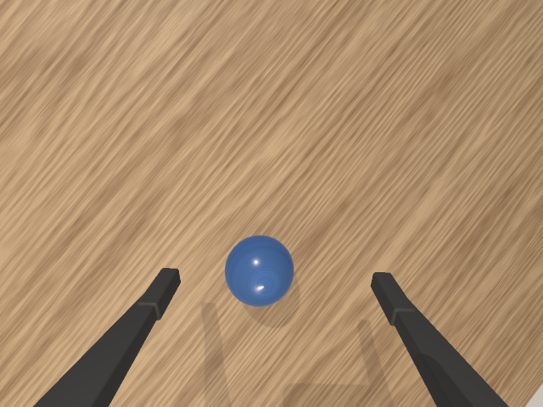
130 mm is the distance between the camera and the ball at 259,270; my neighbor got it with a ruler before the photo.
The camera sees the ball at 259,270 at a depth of 130 mm.
